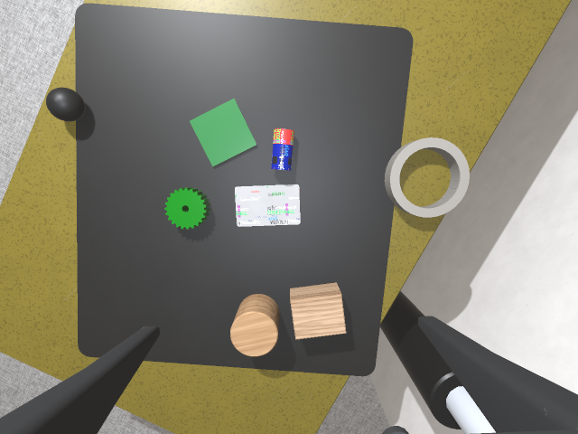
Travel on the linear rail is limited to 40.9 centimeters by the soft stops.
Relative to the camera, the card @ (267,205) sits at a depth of 42.6 centimeters.
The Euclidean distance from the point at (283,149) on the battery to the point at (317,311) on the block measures 20.6 centimeters.
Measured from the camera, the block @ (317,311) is 39.8 centimeters away.
